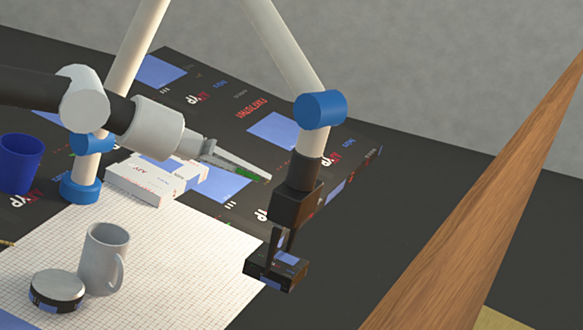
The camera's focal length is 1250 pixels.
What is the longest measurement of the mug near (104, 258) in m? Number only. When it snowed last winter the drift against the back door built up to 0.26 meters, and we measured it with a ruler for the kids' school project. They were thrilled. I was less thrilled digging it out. 0.12
